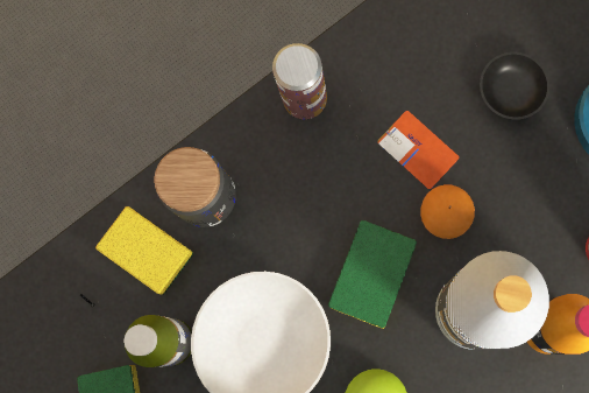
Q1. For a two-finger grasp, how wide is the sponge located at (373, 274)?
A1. 6.6 cm

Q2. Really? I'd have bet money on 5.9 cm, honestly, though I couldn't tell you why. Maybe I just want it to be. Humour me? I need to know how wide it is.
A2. 6.6 cm

